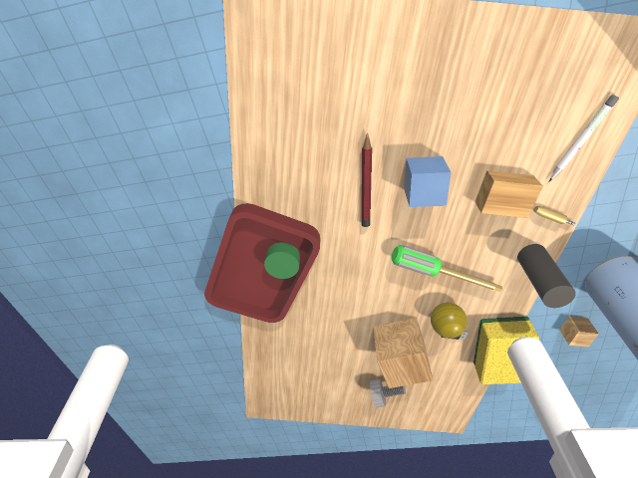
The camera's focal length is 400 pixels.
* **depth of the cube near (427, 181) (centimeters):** 36.3
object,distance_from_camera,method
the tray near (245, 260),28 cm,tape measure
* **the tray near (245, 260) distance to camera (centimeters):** 28
